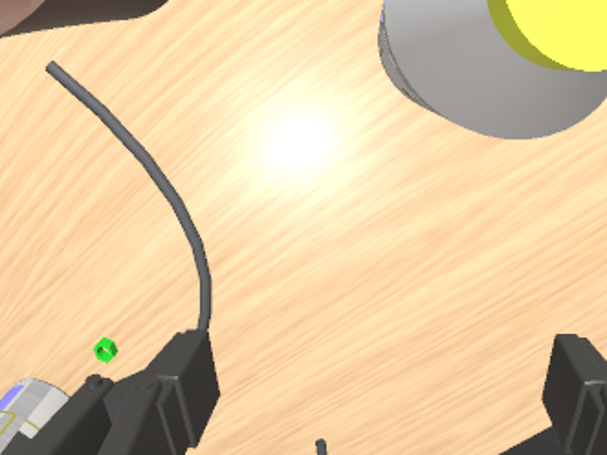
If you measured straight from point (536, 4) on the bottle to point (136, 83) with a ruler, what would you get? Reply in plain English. ~0.2m
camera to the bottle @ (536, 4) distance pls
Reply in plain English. It's 0.07m away.
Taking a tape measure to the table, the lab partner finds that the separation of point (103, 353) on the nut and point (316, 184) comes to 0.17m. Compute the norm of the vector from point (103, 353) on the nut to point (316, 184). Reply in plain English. Straight line: 0.17m.
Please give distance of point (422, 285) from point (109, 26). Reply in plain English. It comes to 0.21m.
